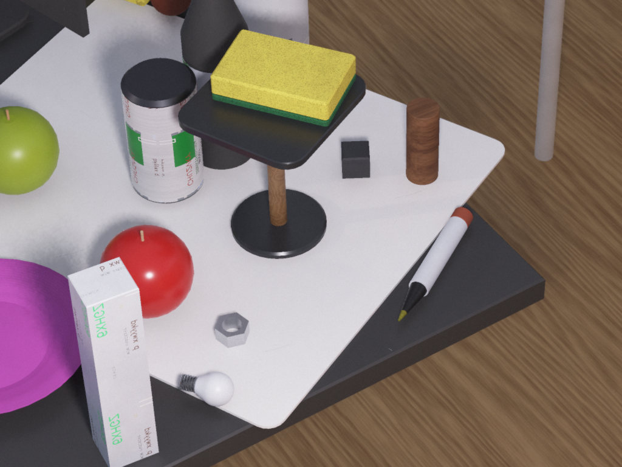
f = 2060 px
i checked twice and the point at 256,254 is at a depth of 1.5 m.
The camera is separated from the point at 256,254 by 1.5 m.
